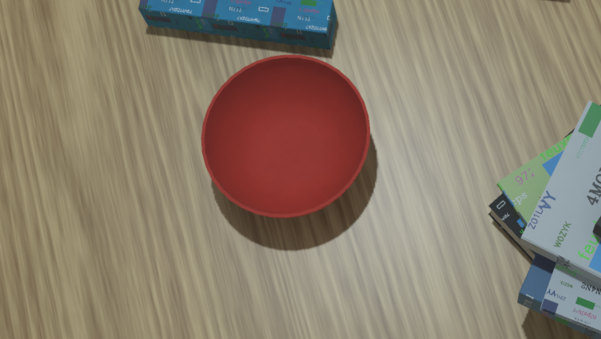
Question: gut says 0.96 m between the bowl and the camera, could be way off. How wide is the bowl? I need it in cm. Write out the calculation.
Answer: Depth ≈ 120.2 cm
Edges: (226, 196), (346, 76)
Apparent size = √((346 - 226)² + (196 - 76)²) = 170 px
Focal length ≈ 1310 px
Actual size = depth × apparent size / focal length = 120.2 × 170 / 1310 = 15.6 cm
